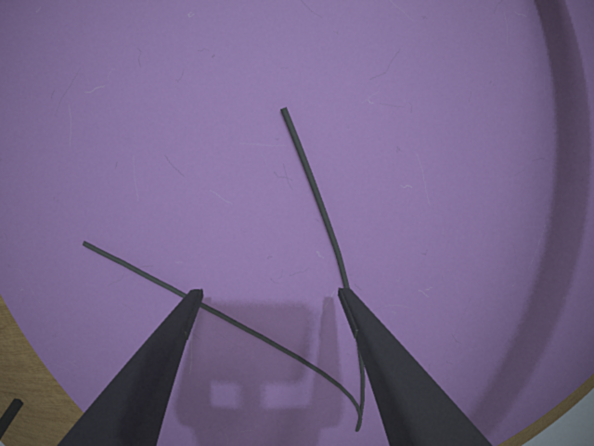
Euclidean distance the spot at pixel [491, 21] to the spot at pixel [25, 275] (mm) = 344
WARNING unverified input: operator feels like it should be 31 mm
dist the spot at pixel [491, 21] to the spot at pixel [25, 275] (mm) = 344
